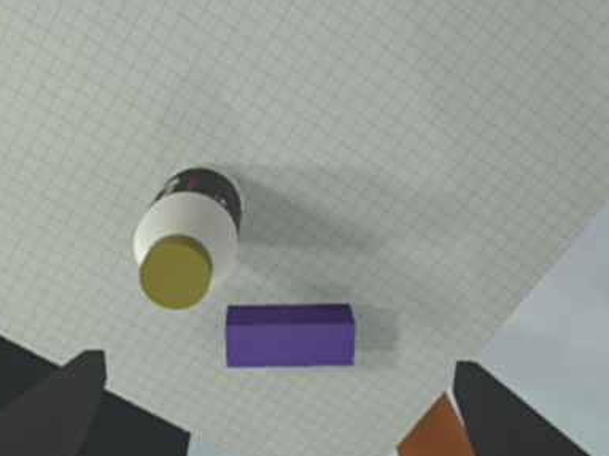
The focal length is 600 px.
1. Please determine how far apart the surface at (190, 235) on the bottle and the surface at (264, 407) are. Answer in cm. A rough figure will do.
20 cm
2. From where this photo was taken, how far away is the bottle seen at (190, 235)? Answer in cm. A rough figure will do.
26 cm
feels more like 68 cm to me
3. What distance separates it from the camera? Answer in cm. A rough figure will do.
26 cm
